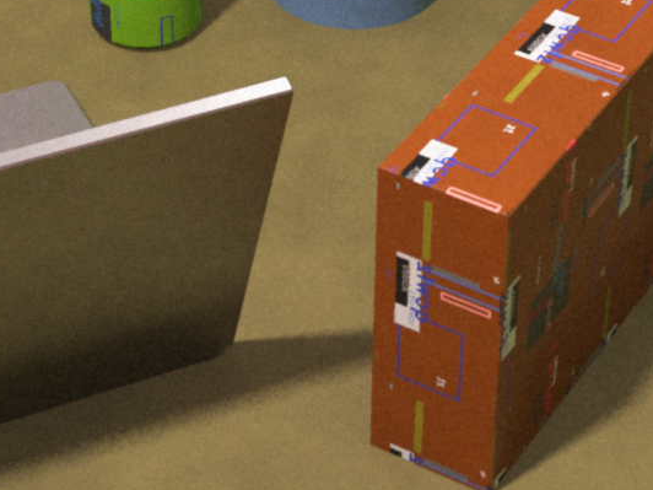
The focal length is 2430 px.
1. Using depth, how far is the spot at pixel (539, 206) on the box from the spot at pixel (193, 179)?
About 0.146m
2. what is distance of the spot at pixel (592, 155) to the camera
About 1.06m
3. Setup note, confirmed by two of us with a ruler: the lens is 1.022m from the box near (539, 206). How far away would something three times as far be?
3.066m
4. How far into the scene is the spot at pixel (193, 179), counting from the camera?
About 1.015m
